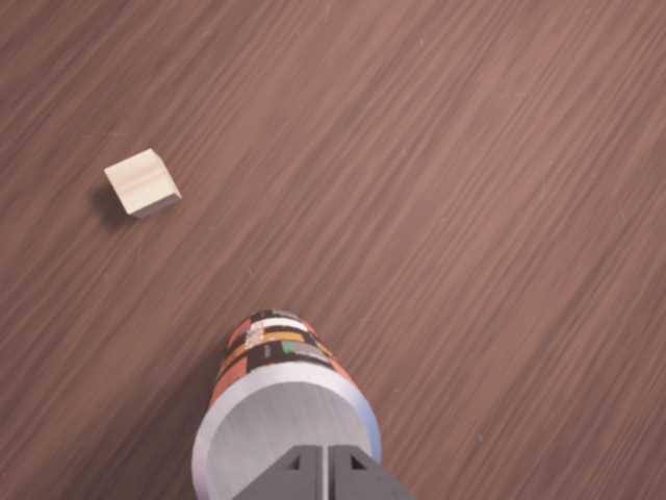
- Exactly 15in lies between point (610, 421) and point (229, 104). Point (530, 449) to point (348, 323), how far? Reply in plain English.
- It comes to 6.9in.
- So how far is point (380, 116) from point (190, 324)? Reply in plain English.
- Straight line: 7.8in.
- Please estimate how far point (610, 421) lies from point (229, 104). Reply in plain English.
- The stated value is 15in.
